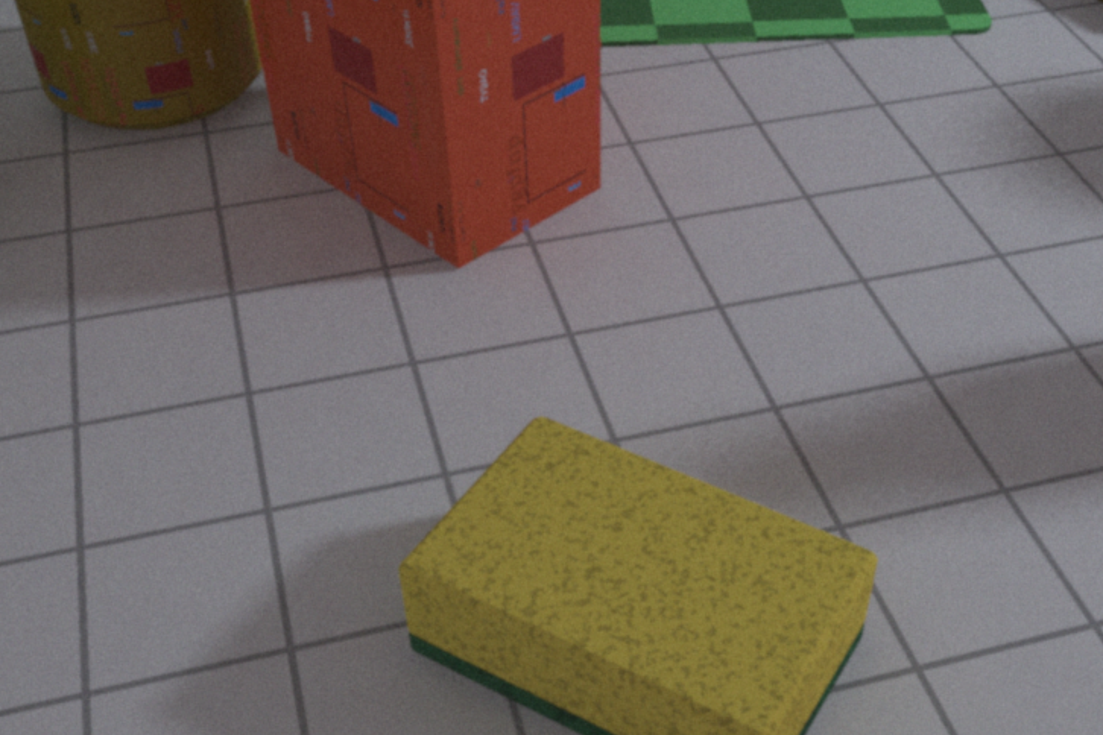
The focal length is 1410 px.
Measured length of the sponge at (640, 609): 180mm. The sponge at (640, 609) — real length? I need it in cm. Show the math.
True span: about 18.0 cm (given)
Answer: 18.0 cm
